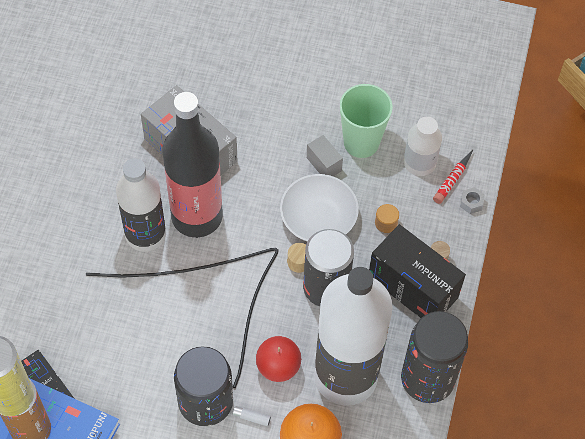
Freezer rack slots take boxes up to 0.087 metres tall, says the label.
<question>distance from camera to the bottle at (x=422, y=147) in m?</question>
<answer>The bottle at (x=422, y=147) sits about 1.88 metres away.</answer>
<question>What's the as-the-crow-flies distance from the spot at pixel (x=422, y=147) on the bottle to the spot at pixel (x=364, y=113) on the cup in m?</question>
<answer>~0.12 metres</answer>
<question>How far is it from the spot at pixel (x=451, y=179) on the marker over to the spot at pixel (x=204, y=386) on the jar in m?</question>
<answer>About 0.52 metres apart.</answer>
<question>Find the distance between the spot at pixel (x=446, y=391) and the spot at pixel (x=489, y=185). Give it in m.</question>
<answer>Just about 0.35 metres.</answer>
